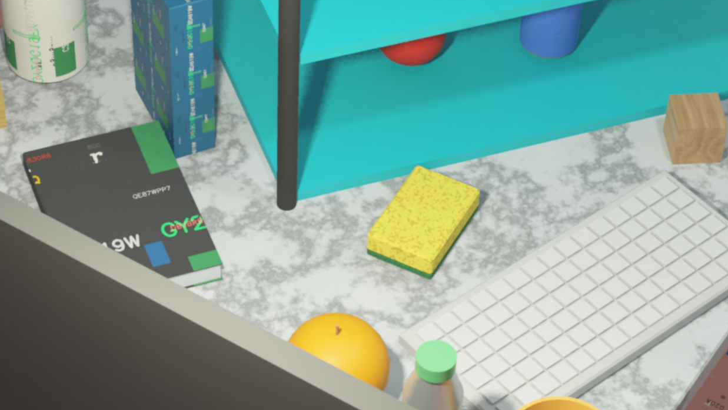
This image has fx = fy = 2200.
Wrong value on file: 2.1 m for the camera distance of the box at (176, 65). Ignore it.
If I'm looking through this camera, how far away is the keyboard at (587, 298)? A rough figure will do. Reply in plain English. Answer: Approximately 1.8 m.
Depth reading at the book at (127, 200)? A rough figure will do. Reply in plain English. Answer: 1.8 m from the camera.
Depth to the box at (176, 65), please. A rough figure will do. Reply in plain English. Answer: Somewhere near 1.8 m.
